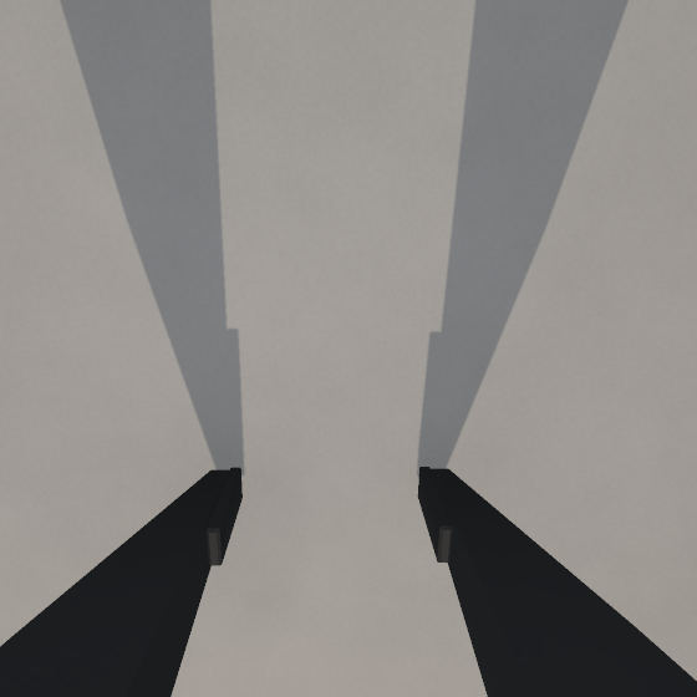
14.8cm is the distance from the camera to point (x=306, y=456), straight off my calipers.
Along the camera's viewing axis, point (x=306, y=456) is 14.8cm out.
